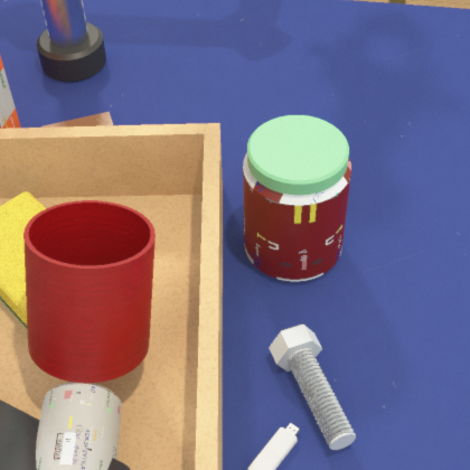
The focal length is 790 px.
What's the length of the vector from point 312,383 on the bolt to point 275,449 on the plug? 5.1 cm.
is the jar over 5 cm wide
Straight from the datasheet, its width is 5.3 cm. Yes.
